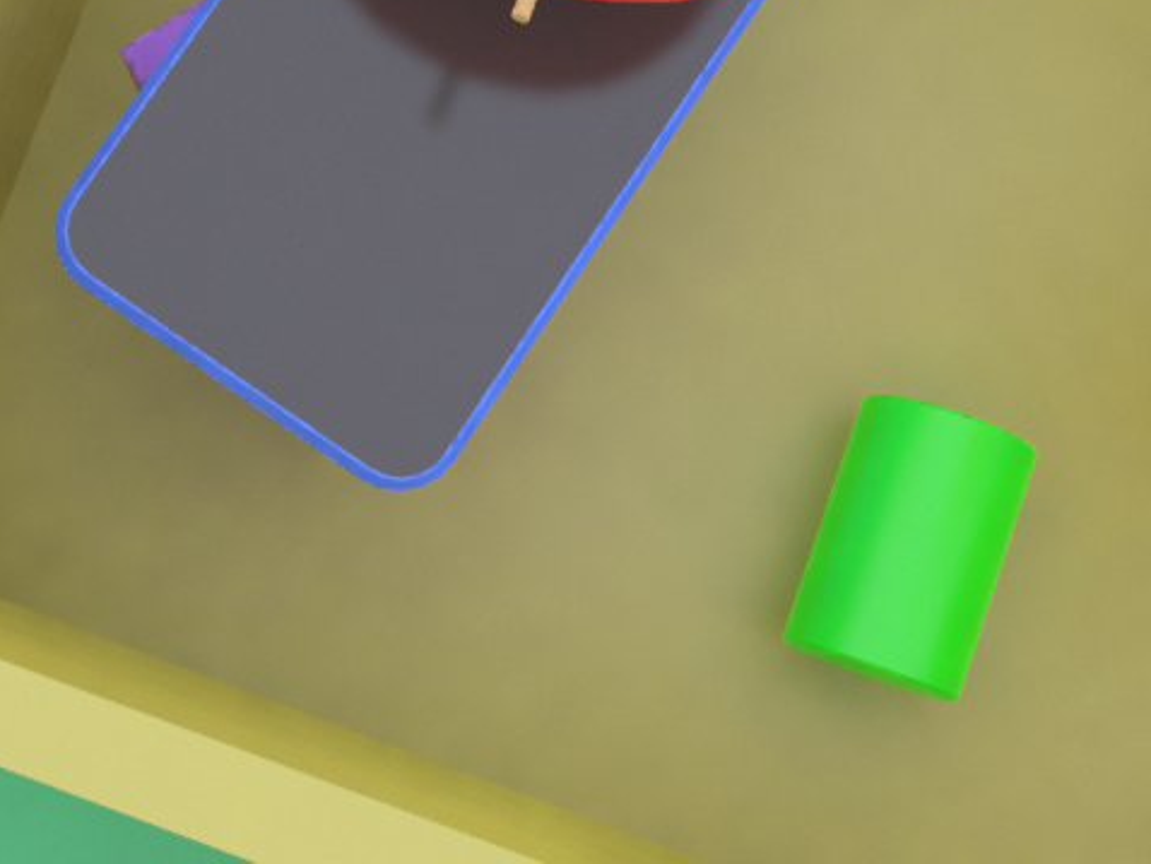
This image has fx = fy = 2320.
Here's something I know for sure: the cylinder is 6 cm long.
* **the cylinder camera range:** 50 cm
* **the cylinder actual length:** 6 cm
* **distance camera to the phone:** 45 cm
